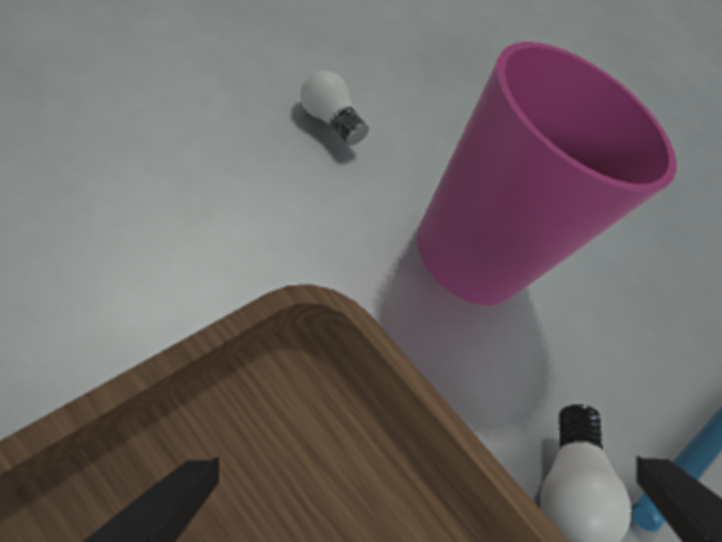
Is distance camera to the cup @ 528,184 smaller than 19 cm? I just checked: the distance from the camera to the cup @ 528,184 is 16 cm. Yep.
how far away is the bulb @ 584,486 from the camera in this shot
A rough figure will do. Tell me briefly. 16 cm from the camera.
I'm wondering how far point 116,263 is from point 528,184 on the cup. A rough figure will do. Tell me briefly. 11 cm
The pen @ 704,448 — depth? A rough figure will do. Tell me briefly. That's 20 cm.
